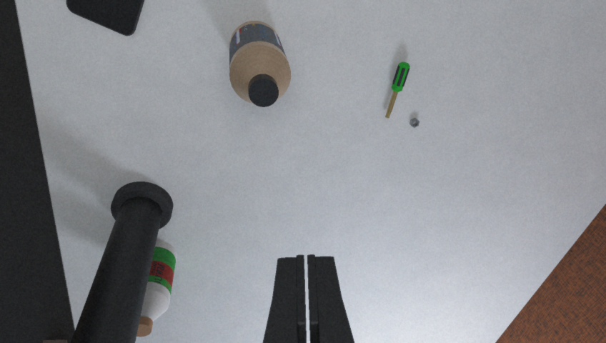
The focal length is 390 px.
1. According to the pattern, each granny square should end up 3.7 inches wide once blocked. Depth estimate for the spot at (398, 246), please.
The range from the camera to the spot at (398, 246) is 30.3 inches.
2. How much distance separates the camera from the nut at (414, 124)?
Measured from the camera, the nut at (414, 124) is 23.9 inches away.
